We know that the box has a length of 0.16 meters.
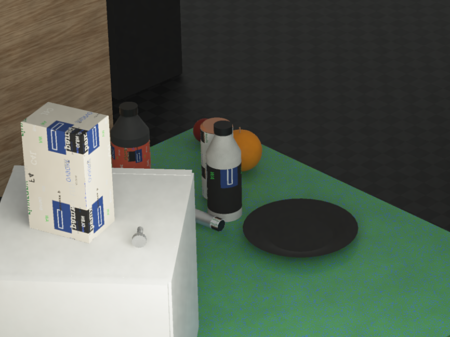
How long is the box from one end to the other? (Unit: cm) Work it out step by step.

Real size ≈ 16.0 cm, as given
There's nothing to calculate: the length is 16.0 cm.
